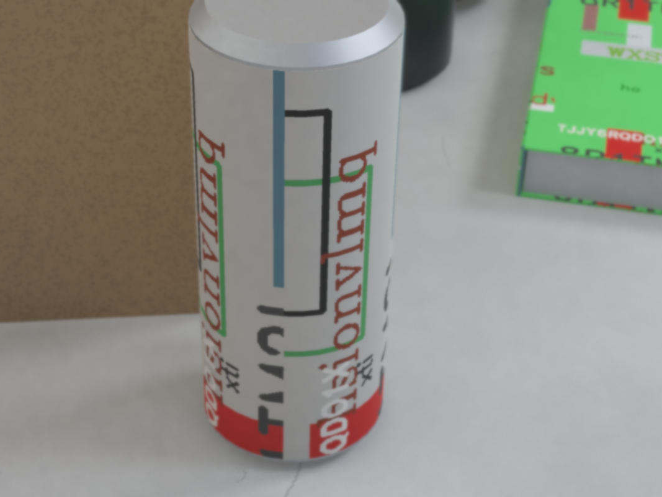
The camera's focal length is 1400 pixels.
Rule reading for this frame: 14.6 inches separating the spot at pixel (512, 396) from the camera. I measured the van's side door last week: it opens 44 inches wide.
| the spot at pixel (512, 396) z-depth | 14.6 inches |
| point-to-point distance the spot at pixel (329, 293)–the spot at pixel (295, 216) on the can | 0.9 inches |
